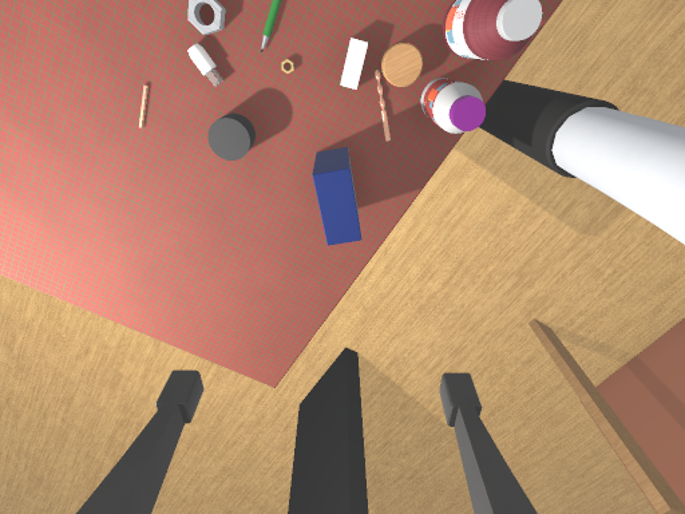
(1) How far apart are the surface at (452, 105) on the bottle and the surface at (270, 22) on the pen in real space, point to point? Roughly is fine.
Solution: Between the surface at (452, 105) on the bottle and the surface at (270, 22) on the pen, the distance is 0.21 metres.
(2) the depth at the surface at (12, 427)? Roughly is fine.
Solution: The camera is separated from the surface at (12, 427) by 2.1 metres.
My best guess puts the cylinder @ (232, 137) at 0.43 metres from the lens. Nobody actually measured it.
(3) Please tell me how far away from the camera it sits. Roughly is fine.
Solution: The range from the camera to the cylinder @ (232, 137) is 0.44 metres.
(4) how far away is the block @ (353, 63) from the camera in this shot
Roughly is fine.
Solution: The depth of the block @ (353, 63) is 0.42 metres.
